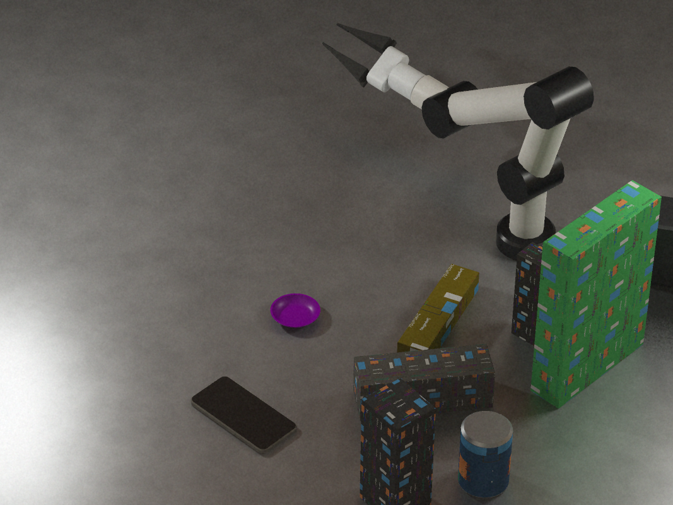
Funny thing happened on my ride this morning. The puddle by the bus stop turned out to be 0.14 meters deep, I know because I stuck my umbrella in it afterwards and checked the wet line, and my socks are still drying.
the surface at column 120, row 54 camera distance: 4.2 meters
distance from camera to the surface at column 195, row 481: 3.4 meters
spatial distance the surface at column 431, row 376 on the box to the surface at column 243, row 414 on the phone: 0.29 meters
